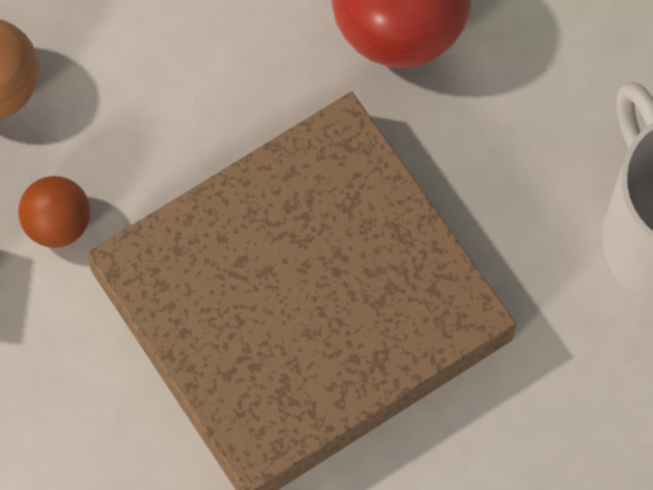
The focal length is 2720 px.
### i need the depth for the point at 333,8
The distance between the lens and the point at 333,8 is 1.52m.

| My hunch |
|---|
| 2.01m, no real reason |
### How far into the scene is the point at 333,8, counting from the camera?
The range from the camera to the point at 333,8 is 1.52m.

